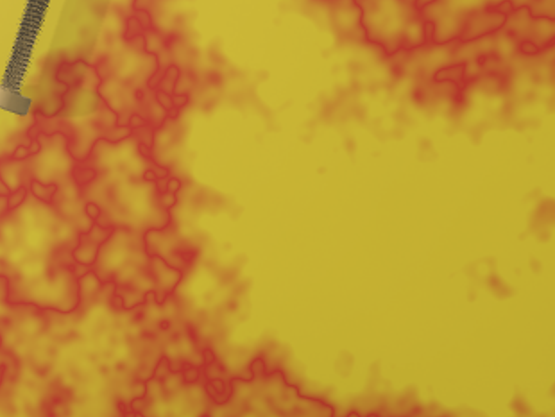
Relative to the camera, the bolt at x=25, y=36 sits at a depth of 18 cm.
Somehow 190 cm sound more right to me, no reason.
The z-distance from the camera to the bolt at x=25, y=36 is 18 cm.
